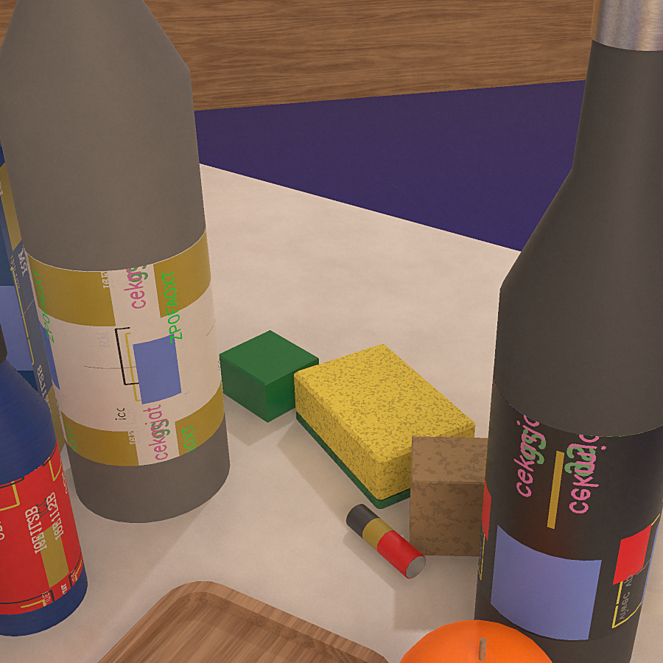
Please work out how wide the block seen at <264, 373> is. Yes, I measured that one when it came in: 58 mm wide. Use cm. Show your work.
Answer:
Real span ≈ 5.8 cm, as given
There's nothing to calculate: the width is 5.8 cm.
